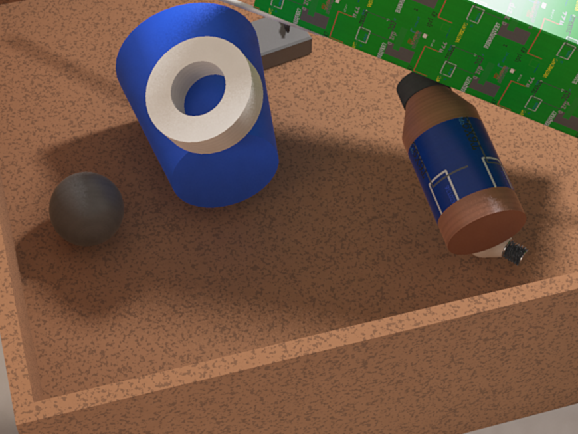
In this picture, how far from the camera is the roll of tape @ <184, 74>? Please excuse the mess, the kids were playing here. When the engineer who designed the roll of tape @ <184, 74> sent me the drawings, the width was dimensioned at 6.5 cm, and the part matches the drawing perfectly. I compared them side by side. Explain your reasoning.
True size = 6.5 cm (given)
Edge pixels: (164, 54), (245, 135)
Size in pixels = sqrt((245 - 164)^2 + (135 - 54)^2) = 115 px
Focal length ≈ 1280 px
Distance = focal length * true size / size in pixels = 1280 * 6.5 / 115 = 72.3 cm
